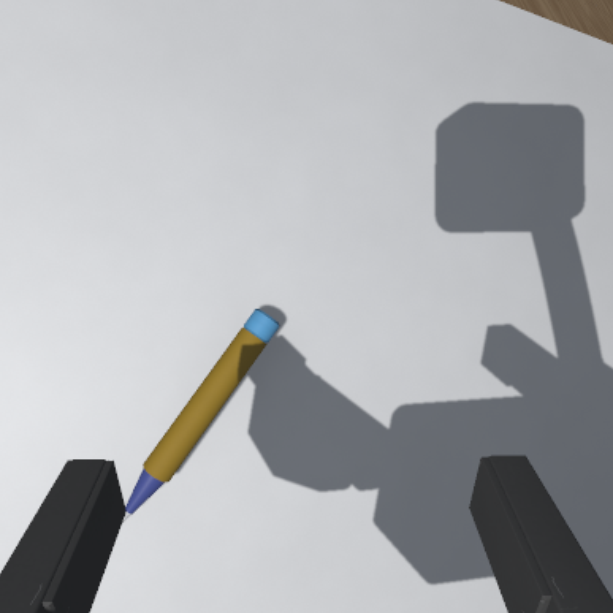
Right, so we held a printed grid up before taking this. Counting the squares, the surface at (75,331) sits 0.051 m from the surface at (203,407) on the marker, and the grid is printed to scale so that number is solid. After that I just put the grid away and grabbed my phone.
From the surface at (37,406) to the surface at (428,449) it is 0.14 m.
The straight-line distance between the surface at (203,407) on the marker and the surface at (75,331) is 0.051 m.
